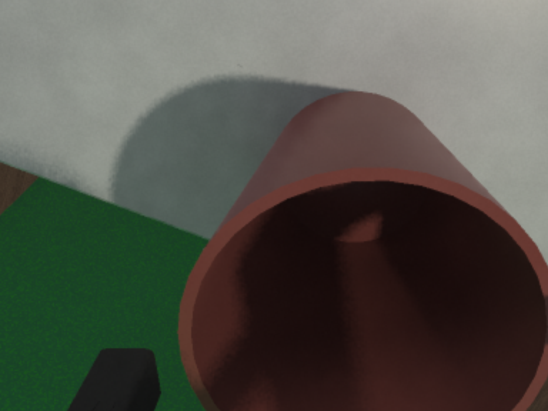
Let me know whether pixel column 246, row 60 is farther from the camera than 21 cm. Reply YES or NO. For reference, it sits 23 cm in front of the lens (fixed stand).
YES
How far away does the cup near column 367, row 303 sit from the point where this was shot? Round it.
22 cm
